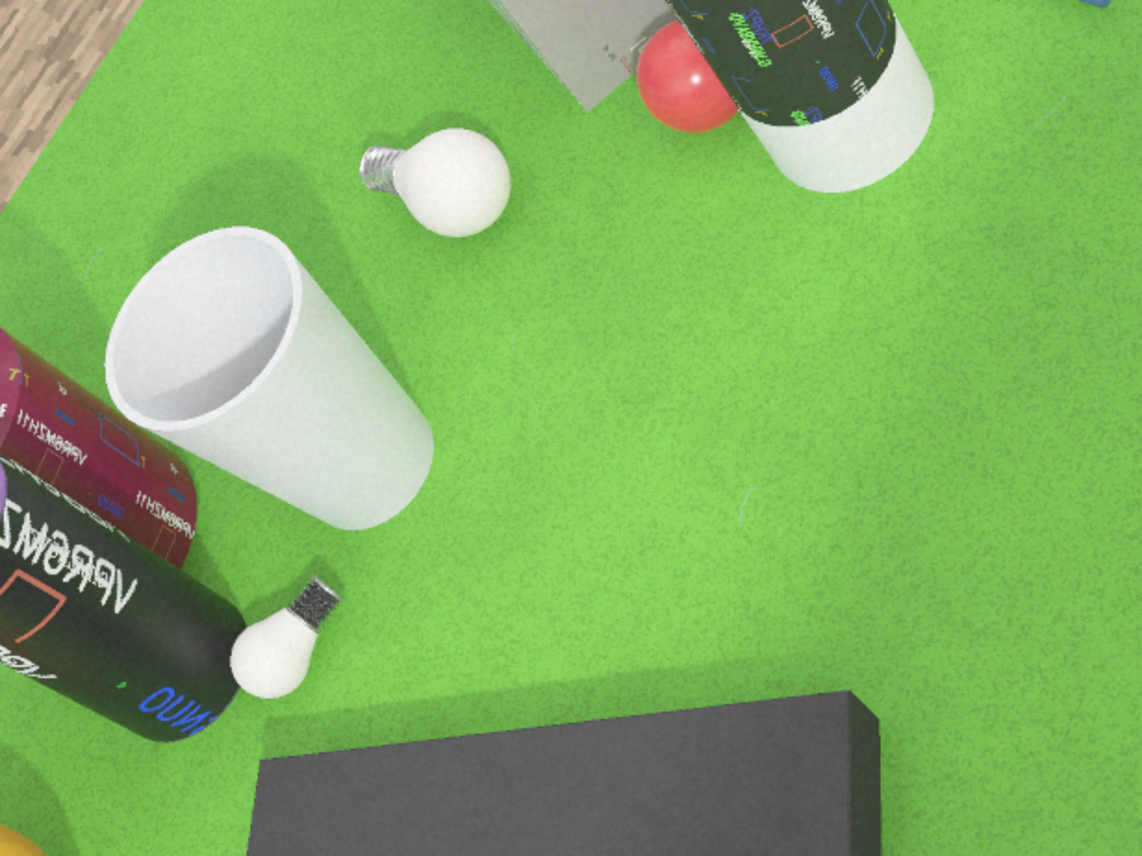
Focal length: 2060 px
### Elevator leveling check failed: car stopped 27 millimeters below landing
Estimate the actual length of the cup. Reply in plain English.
It comes to about 113 millimeters.

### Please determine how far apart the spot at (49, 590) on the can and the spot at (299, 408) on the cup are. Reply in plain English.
91 millimeters or so.

